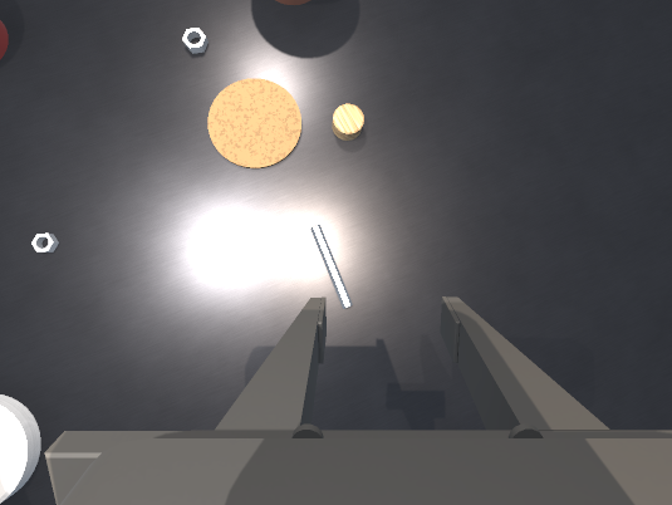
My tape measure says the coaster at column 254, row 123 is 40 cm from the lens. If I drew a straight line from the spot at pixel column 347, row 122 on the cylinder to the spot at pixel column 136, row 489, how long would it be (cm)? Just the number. 36.5
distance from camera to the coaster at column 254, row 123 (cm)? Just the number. 40
